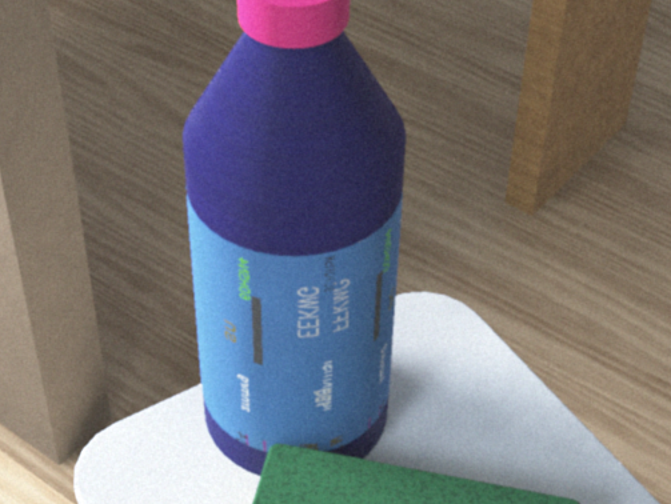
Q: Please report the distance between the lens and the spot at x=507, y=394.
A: Approximately 0.5 m
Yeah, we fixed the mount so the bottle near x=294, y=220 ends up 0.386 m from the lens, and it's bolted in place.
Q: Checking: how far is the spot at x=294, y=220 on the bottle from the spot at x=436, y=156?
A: Approximately 1.831 m
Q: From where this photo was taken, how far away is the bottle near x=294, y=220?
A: 0.386 m
